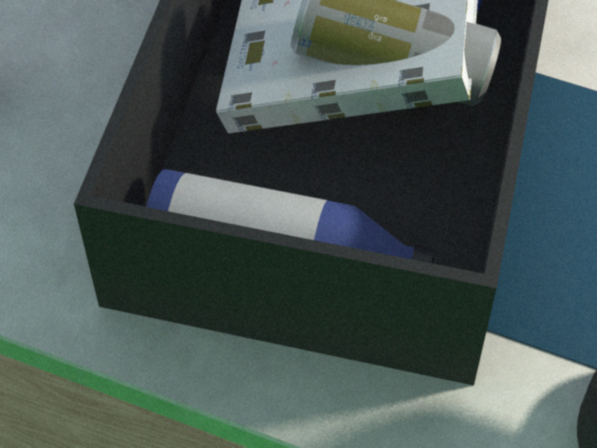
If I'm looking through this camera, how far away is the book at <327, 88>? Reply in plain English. Roughly 85.4 centimetres.
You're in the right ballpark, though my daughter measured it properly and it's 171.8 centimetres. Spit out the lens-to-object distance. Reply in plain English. The camera is 171.8 centimetres from the book at <327, 88>.
